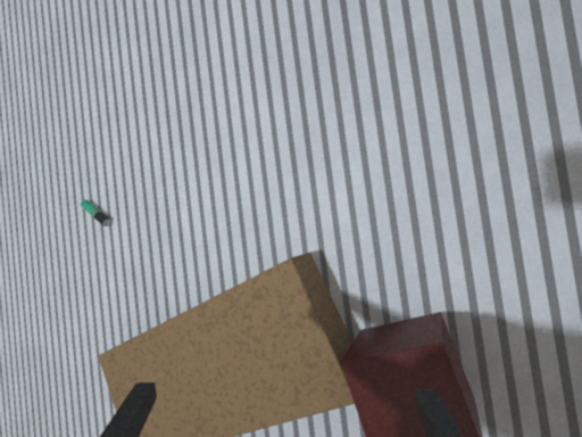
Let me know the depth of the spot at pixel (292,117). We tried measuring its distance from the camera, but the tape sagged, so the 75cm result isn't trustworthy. 26.5cm
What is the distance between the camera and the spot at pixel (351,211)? 24.5cm
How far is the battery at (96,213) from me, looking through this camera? 35.3cm
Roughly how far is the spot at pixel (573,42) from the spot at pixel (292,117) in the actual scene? 18.4cm
